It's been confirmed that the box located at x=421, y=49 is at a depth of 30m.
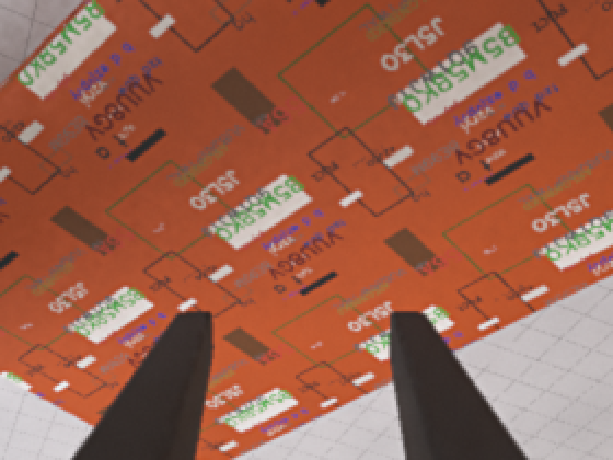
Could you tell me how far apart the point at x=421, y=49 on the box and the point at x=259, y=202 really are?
Around 0.047m, point to point.
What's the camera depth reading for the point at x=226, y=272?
About 0.157m from the camera.
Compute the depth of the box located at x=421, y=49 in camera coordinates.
About 0.116m, going by the photo. Is 30m a typo?
